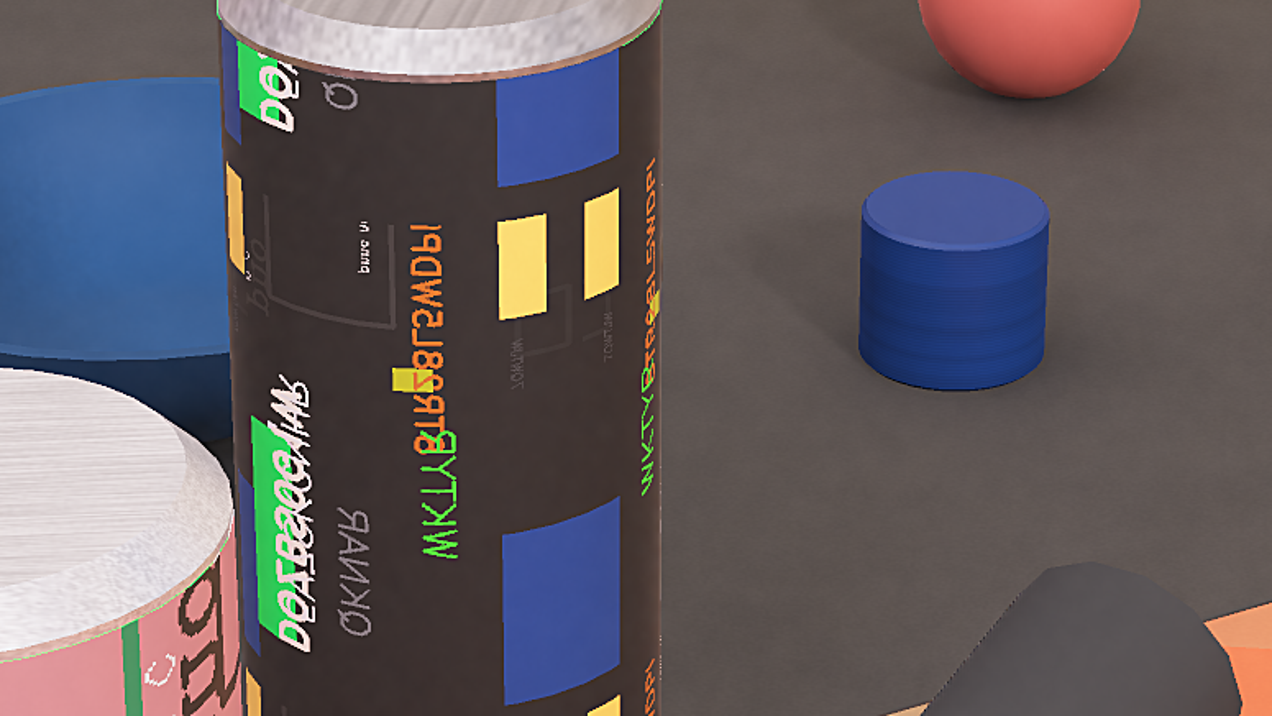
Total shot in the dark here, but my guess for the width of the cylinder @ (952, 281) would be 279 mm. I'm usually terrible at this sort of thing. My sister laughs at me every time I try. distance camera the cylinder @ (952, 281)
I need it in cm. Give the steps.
Real span ≈ 3.1 cm
Edges: (861, 279), (1047, 283)
Apparent span = √((1047 - 861)² + (283 - 279)²) = 186 px
Focal length ≈ 4320 px
Depth = focal length × real span / apparent span = 4320 × 3.1 / 186 = 72.0 cm
